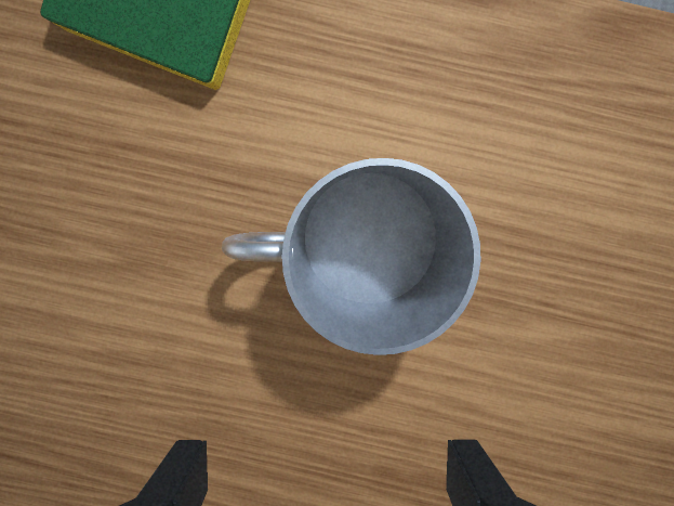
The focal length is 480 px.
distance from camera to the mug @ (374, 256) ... 30.4 cm
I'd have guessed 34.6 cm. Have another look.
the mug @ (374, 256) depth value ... 30.4 cm
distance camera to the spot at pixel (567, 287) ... 30.9 cm
